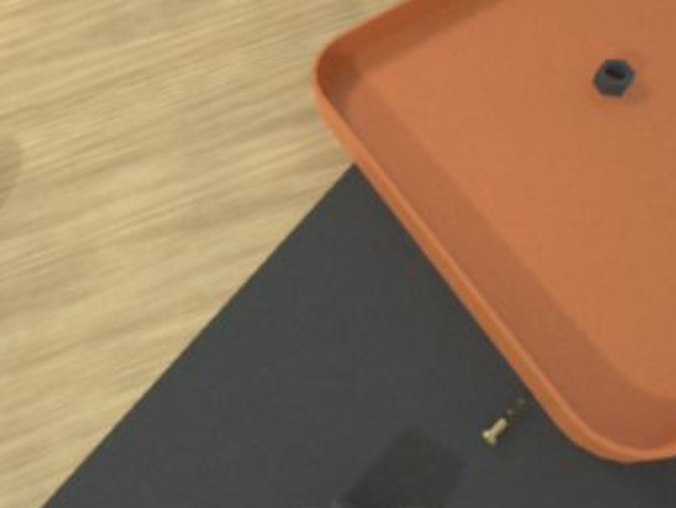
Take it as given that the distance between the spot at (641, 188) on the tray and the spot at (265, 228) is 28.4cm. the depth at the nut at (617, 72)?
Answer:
Approx. 42.2cm
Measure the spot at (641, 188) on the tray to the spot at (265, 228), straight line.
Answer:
28.4cm
